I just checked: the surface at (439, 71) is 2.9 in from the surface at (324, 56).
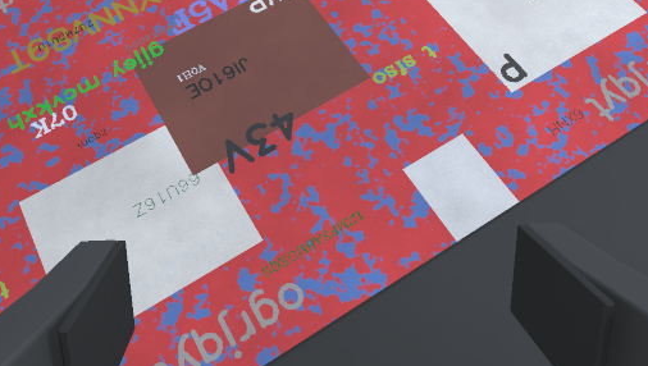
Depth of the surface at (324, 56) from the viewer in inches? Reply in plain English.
13.6 in from the camera.

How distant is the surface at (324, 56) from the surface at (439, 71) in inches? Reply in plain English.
It comes to 2.9 in.

